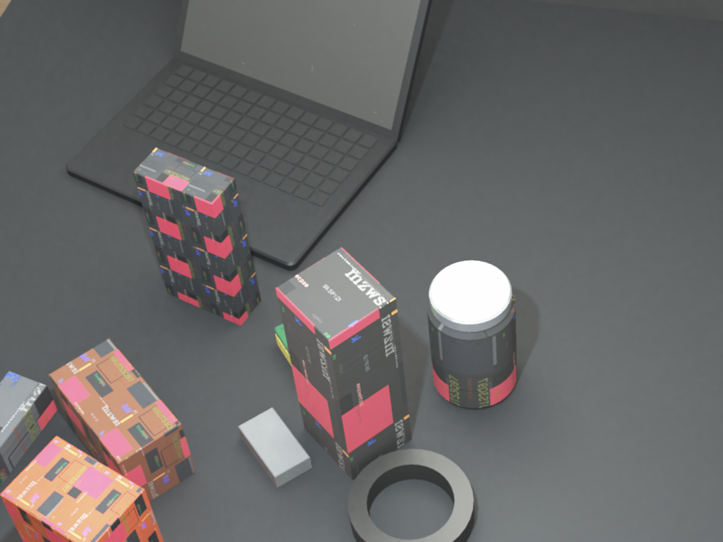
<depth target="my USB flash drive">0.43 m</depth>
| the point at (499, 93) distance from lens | 1.67 m. |
